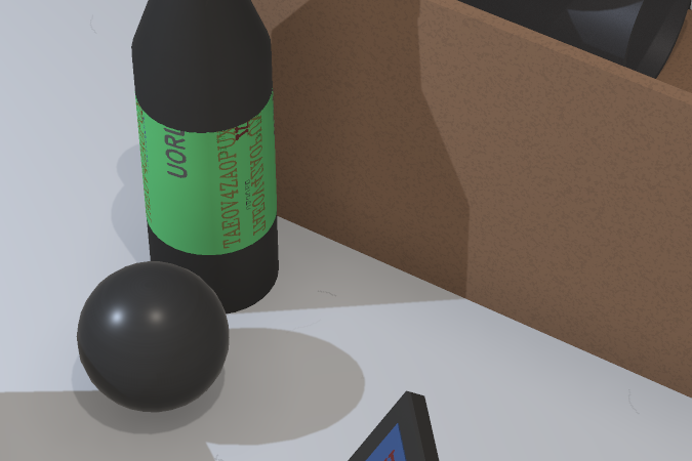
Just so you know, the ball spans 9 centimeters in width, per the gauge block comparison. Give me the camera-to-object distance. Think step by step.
Real span = 9.0 cm (given)
Opposite edges: (77, 336), (229, 336)
Apparent span = 229 - 77 = 152 px
Focal length ≈ 2410 px
Depth = focal length × real span / apparent span = 2410 × 9.0 / 152 = 142.7 cm
